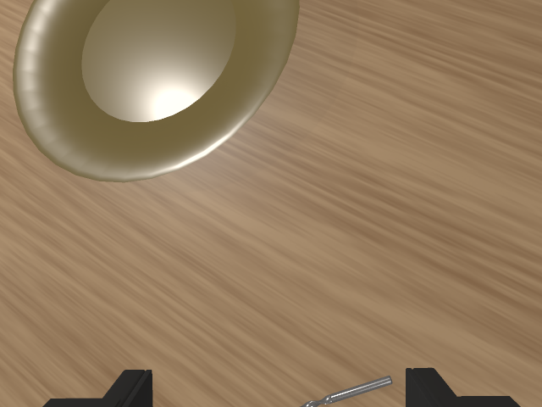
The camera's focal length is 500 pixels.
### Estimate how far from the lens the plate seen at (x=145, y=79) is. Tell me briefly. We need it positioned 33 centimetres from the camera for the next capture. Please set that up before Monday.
Looks like 25 centimetres.

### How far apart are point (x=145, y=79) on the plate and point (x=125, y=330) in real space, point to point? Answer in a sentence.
I get 12 centimetres.

